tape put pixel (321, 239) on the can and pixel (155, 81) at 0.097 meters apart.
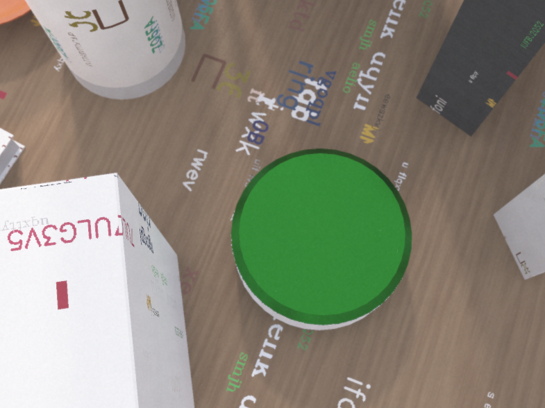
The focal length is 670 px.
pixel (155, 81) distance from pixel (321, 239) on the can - 0.097 meters
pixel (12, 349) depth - 0.147 meters
